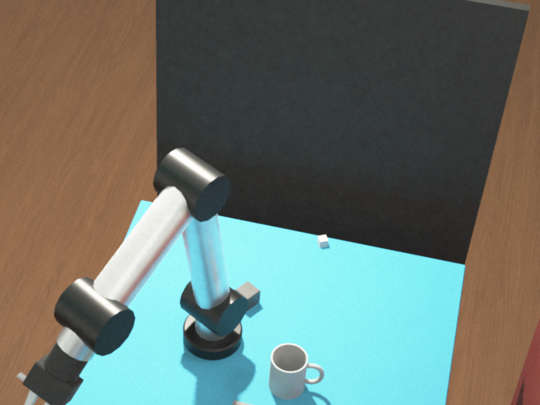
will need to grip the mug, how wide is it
Roughly 0.1m.
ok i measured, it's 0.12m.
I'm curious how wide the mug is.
0.12m.
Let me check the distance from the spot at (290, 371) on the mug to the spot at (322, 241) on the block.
Roughly 0.51m.
